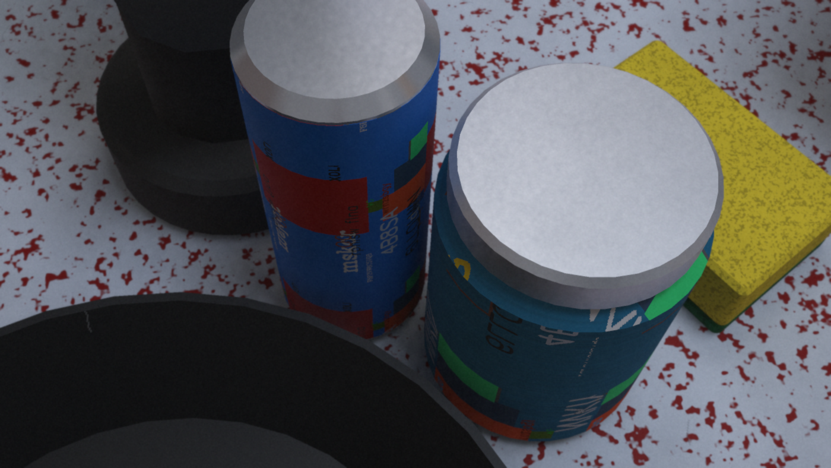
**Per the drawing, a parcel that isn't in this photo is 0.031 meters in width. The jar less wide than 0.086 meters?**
yes

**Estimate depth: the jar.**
~0.216 meters

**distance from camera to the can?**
~0.222 meters

